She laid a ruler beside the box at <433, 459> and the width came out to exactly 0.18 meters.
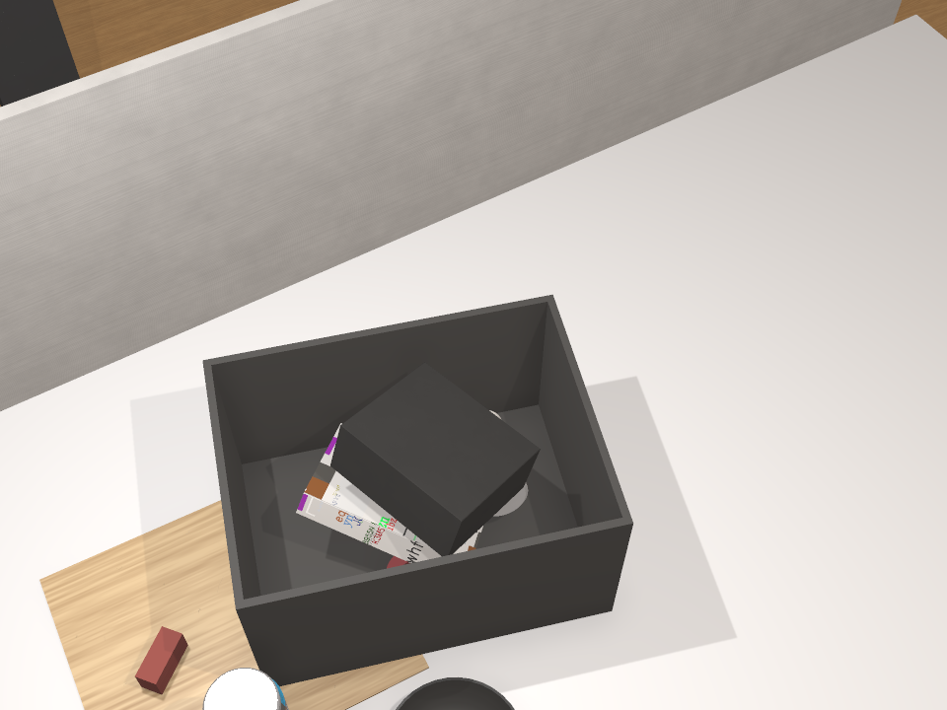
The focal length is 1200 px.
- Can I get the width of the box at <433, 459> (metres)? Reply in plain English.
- Using the given value, 0.18 meters.
